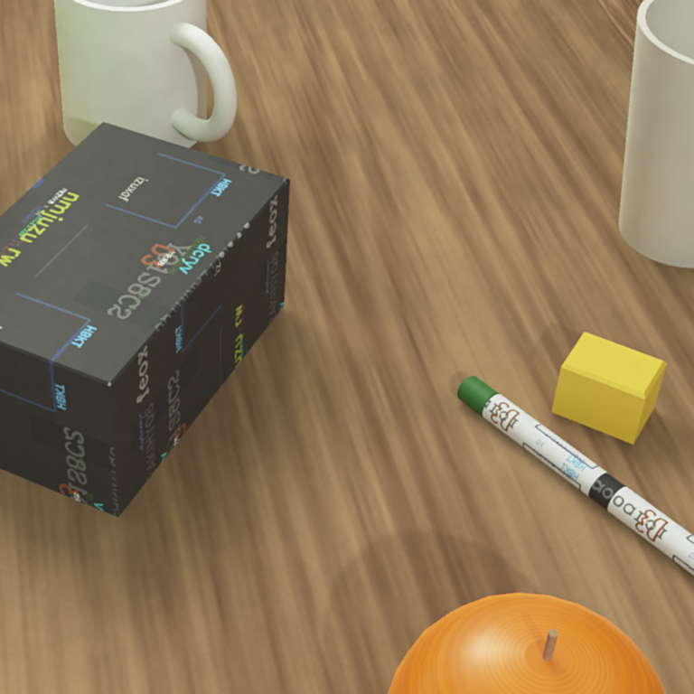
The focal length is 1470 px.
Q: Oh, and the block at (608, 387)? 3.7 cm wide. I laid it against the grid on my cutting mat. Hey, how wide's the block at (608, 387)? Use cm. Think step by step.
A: Actual size = 3.7 cm (your figure)
Answer: 3.7 cm
